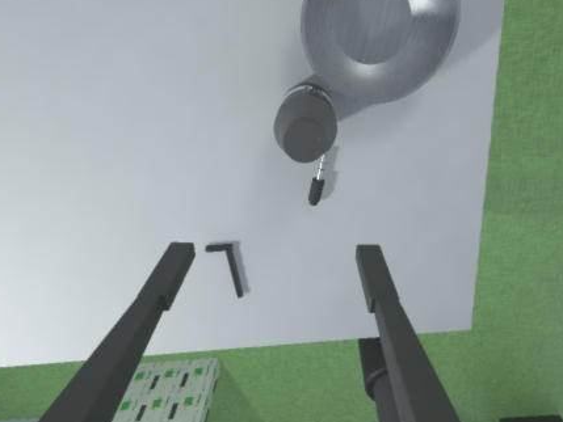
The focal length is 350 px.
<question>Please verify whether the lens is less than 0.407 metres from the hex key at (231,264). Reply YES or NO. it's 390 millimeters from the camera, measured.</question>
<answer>YES.</answer>
